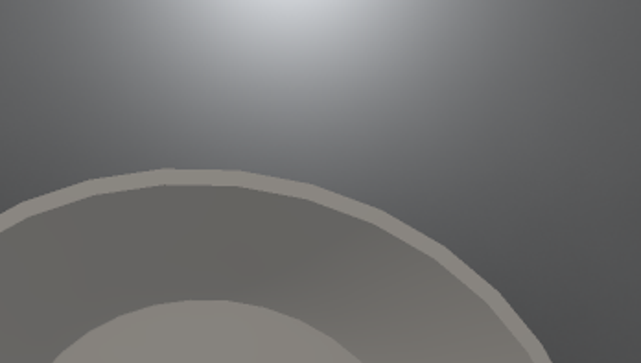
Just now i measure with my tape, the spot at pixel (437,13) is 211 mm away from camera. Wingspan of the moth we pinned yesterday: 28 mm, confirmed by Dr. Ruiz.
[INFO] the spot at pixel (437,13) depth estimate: 211 mm
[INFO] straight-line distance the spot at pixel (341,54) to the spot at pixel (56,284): 59 mm
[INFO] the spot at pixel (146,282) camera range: 218 mm
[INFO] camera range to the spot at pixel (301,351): 225 mm
